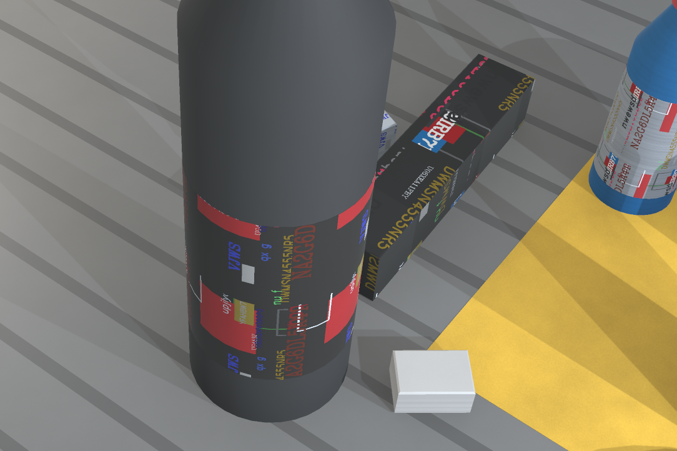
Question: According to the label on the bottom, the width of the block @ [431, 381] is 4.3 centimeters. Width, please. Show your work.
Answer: Actual size ≈ 4.3 cm, as given
No estimate is needed, so the answer is 4.3 cm.
